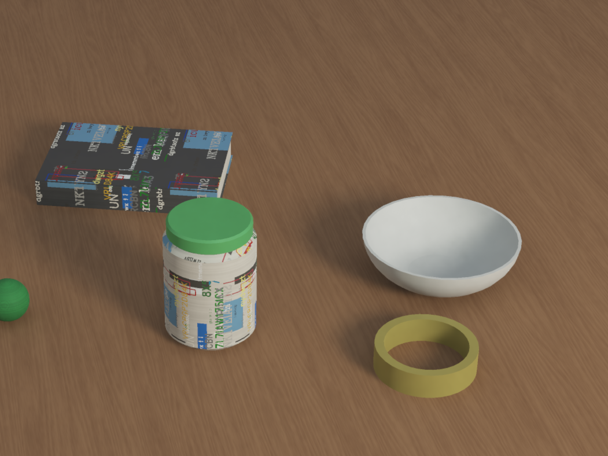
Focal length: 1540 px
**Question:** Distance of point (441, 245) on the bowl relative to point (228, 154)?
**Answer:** 28 cm

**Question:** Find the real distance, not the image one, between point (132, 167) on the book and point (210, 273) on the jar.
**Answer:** 31 cm

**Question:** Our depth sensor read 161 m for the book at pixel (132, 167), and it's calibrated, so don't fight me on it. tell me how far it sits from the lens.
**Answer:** I think there's been a mix-up: it looks like 161 cm, not 161 m.

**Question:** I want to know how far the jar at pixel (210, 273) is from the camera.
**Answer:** 134 cm

